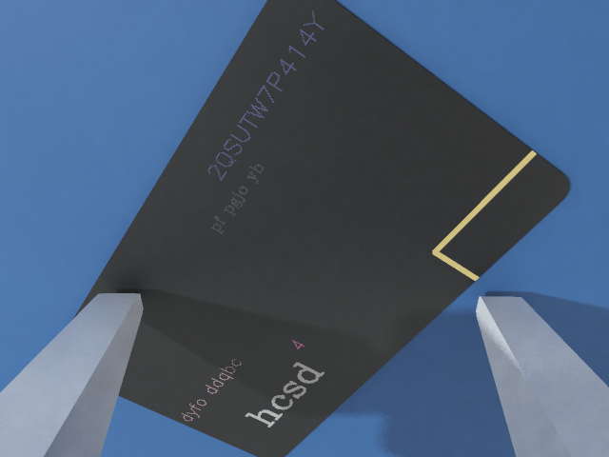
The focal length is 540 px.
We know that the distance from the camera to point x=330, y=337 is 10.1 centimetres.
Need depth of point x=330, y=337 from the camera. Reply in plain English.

10.1 centimetres.

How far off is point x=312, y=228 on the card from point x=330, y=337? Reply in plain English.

It comes to 2.4 centimetres.

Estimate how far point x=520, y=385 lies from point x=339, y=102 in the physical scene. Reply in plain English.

4.7 centimetres

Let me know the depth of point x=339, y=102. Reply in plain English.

That's 7.7 centimetres.

